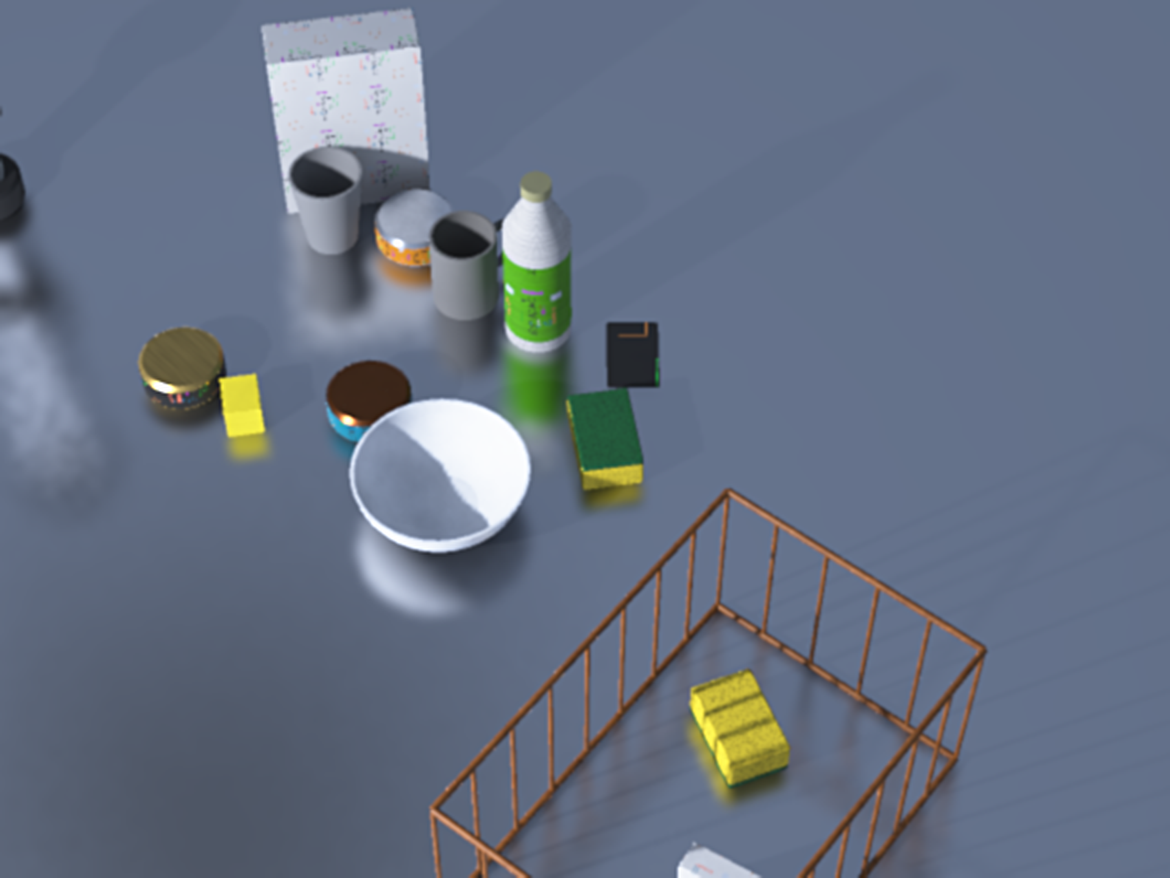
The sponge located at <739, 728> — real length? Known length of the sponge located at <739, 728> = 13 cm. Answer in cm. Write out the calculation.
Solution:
True size: about 13.0 cm, as given
Answer: 13.0 cm
